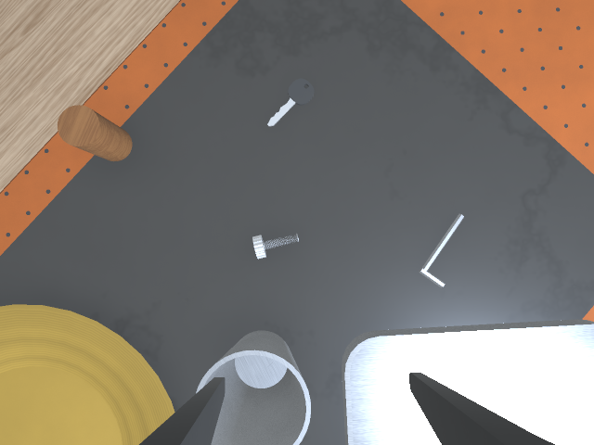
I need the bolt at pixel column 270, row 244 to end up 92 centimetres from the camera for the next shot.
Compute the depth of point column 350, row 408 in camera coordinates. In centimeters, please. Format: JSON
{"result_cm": 33}

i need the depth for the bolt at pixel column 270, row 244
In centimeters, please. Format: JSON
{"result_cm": 33.9}

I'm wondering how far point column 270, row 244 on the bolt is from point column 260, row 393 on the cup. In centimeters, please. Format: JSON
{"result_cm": 12.4}

